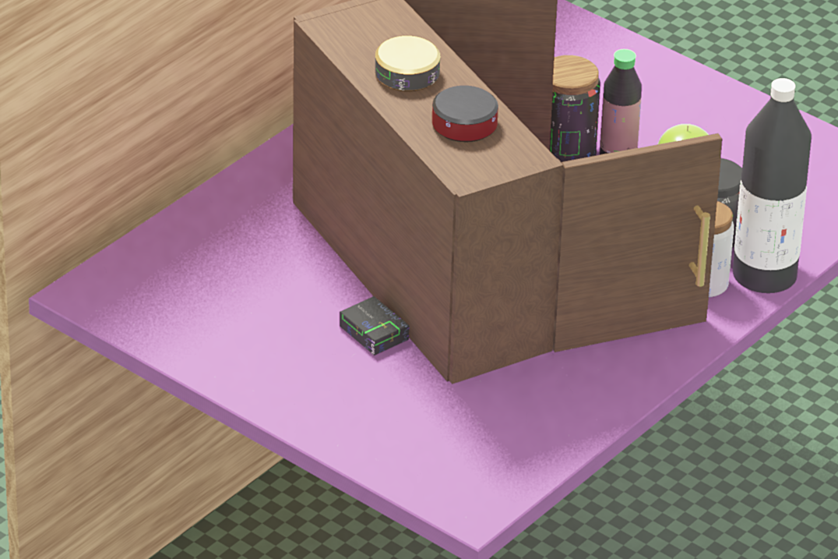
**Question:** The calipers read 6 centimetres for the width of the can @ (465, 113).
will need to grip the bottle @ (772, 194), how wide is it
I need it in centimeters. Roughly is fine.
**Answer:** 6 centimetres

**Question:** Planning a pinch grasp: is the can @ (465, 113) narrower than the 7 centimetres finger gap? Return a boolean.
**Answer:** true

